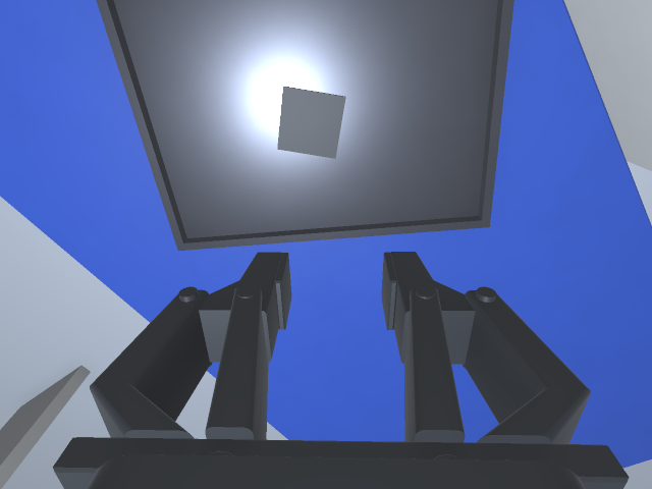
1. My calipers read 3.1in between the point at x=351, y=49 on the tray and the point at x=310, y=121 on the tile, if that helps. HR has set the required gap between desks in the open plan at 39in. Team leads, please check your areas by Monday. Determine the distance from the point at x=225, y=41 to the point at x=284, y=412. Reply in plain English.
I get 21.1in.
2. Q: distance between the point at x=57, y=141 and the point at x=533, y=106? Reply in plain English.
20.2in
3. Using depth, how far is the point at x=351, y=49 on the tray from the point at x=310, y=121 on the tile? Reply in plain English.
I get 3.1in.
